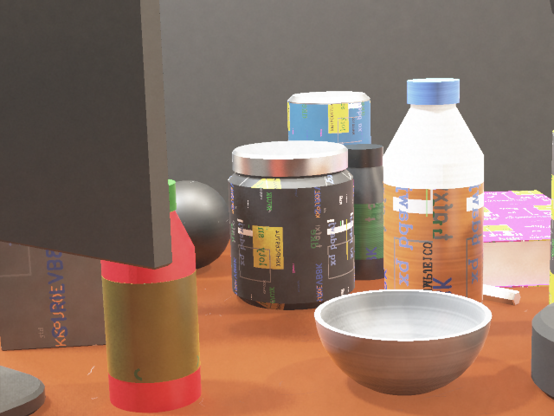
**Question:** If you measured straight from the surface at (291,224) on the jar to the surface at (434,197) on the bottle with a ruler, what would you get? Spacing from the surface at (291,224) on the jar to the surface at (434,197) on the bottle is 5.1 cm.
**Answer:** Straight line: 5.1 cm.

